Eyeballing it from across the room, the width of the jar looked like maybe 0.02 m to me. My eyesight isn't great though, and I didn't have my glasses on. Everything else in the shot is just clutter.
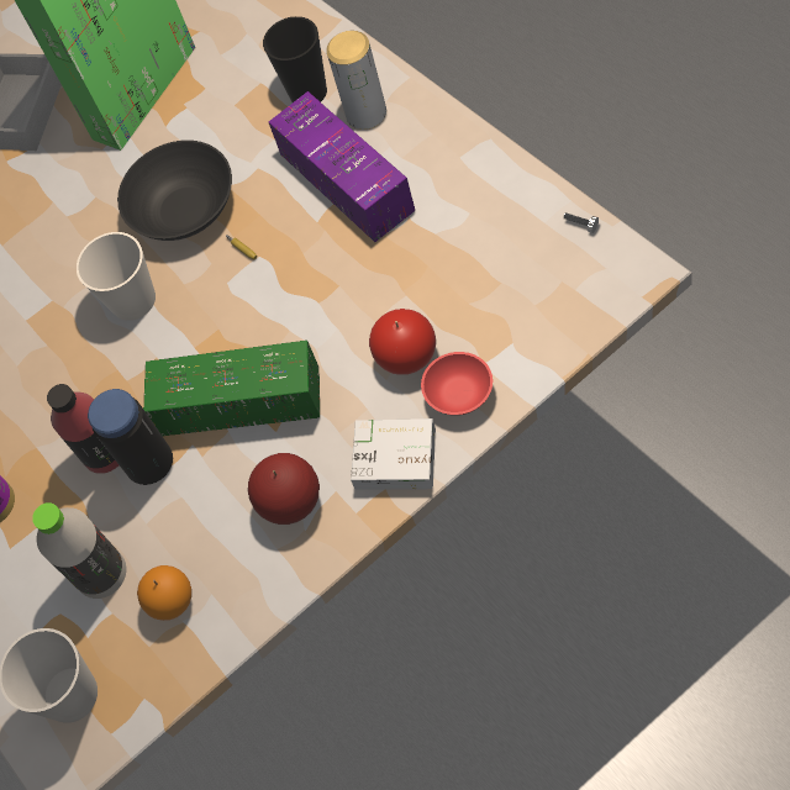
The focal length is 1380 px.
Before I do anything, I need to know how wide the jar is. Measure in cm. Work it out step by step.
Depth ≈ 152.7 cm
Endpoints: (109, 452), (151, 421)
Apparent size = √((151 − 109)² + (452 − 421)²) = 52 px
Physical size = depth × apparent size / focal length = 152.7 × 52 / 1380 = 5.8 cm
